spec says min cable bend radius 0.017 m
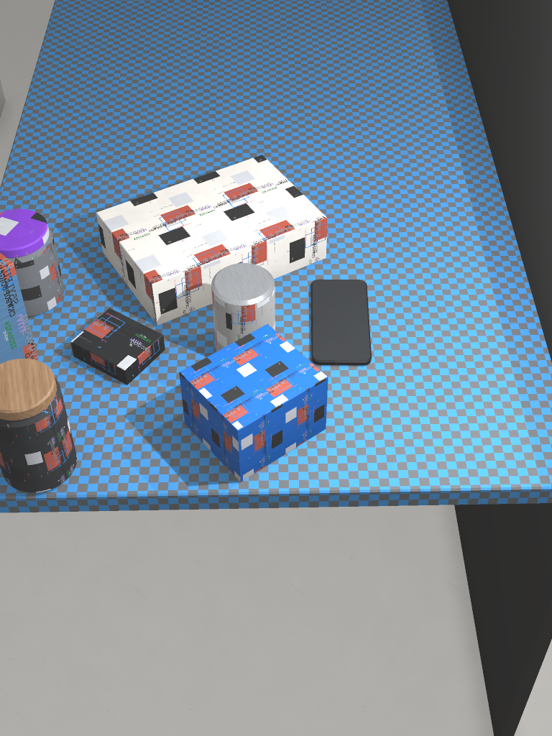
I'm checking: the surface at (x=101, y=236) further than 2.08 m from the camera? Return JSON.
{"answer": false}
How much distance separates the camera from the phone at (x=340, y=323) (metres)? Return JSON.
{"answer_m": 1.26}
